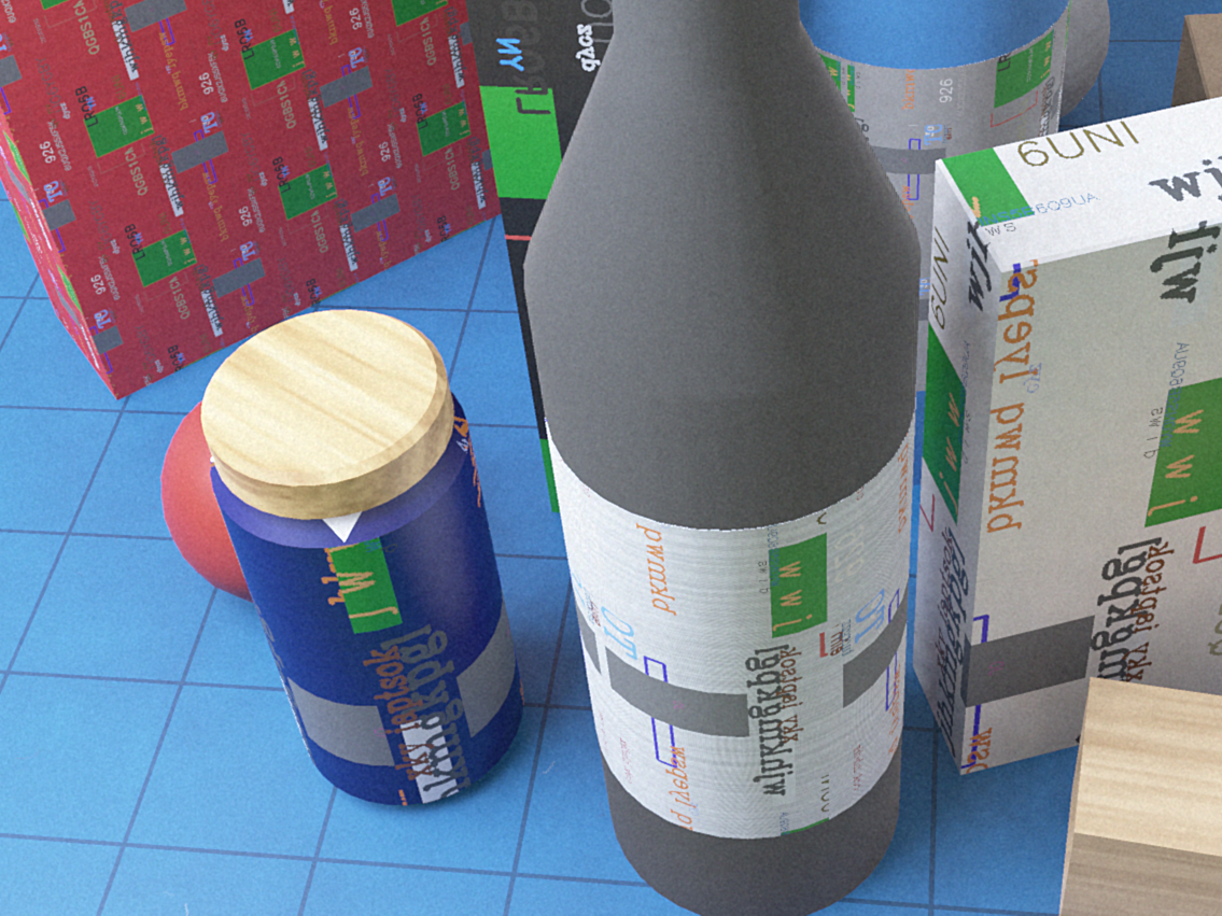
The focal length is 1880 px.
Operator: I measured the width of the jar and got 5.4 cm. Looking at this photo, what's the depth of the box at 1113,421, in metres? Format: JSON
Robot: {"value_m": 0.371}
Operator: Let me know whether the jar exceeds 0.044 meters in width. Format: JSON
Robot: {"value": true}
